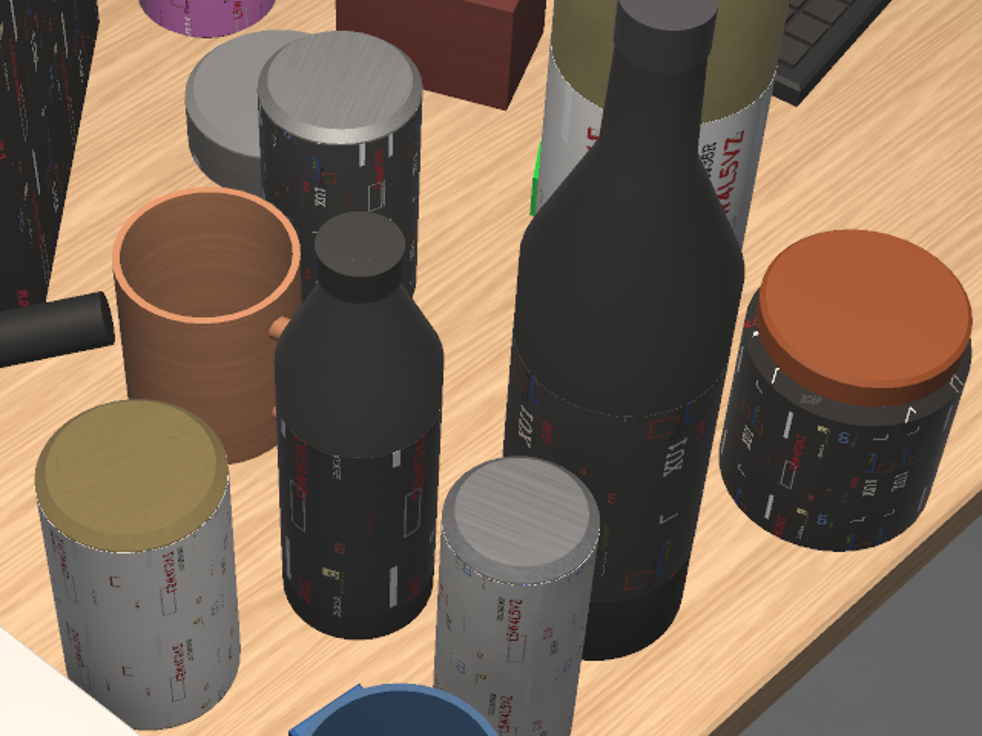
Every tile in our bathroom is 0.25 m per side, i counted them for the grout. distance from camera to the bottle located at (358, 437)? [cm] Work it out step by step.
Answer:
Real size: about 5.8 cm
Opposite edges: (276, 426), (441, 426)
Size in pixels = 441 - 276 = 165 px
Focal length: about 2280 px
Depth = focal length * real size / size in pixels = 2280 * 5.8 / 165 = 80.1 cm
